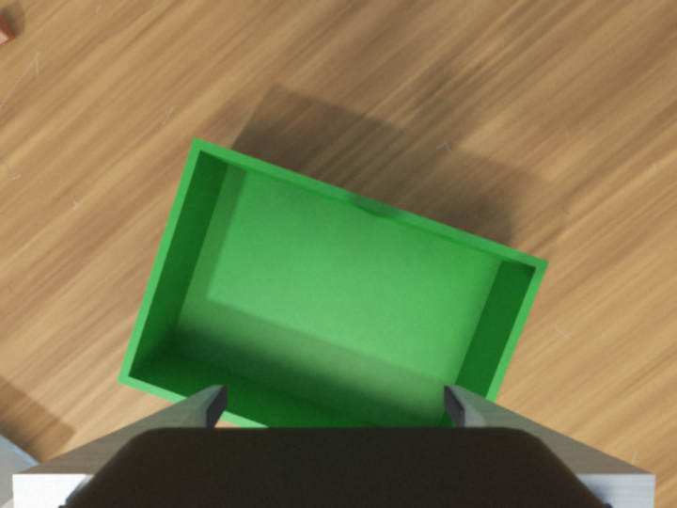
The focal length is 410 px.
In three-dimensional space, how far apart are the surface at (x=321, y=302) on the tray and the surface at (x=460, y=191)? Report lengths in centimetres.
8.4 cm
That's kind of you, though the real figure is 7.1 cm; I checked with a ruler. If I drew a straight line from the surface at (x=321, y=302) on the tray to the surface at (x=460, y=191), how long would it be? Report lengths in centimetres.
7.1 cm
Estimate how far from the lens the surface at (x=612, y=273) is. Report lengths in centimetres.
16.4 cm
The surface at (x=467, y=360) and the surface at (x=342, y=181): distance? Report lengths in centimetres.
8.6 cm
